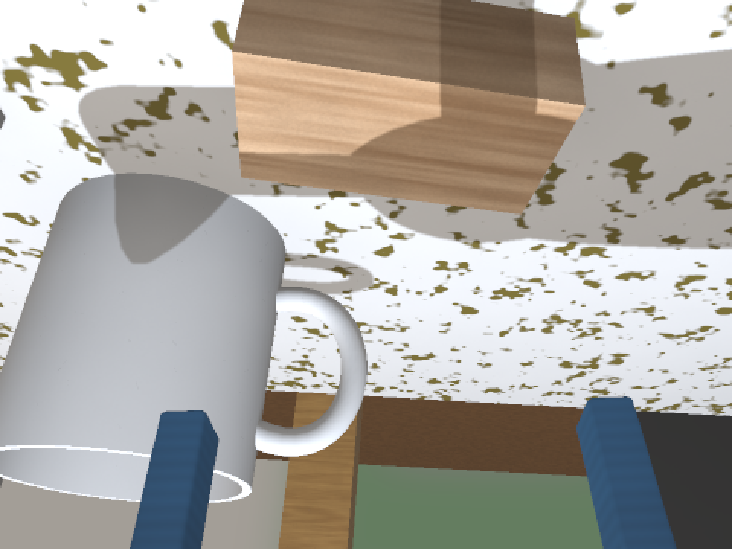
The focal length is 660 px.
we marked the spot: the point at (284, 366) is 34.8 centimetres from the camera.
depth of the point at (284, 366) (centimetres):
34.8
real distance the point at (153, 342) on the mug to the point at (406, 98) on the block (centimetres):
9.8
